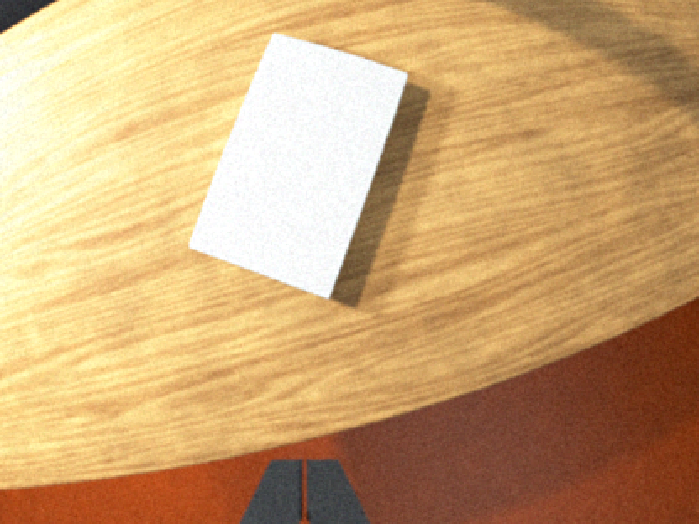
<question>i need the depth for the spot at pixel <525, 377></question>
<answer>approx. 1.214 m</answer>
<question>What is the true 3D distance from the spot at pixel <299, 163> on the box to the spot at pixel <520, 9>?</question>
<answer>approx. 0.294 m</answer>
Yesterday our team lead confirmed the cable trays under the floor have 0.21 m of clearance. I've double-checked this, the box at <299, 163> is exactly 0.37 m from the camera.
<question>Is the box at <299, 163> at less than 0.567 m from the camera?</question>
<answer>yes</answer>
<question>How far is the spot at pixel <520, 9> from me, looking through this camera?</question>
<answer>approx. 0.405 m</answer>
